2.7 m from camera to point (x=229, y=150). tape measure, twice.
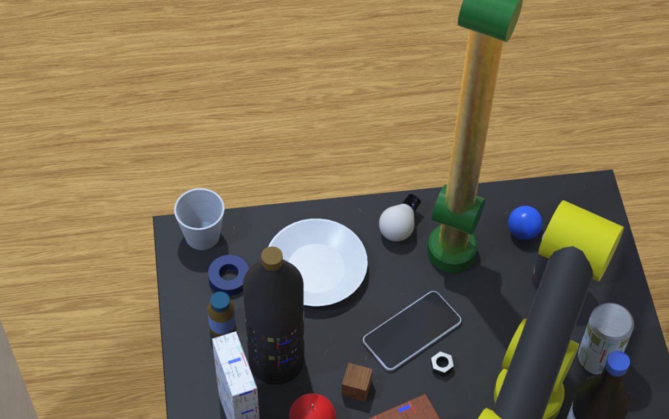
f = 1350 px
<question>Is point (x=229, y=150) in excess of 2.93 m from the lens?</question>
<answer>No.</answer>
